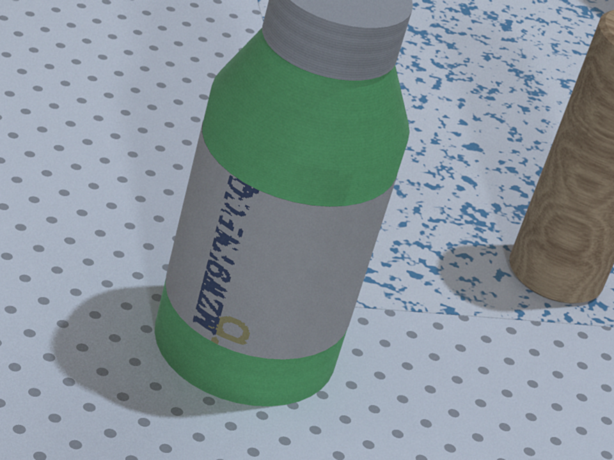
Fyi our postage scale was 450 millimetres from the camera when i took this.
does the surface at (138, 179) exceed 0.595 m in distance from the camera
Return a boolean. false
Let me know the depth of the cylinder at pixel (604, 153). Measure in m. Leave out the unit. 0.444
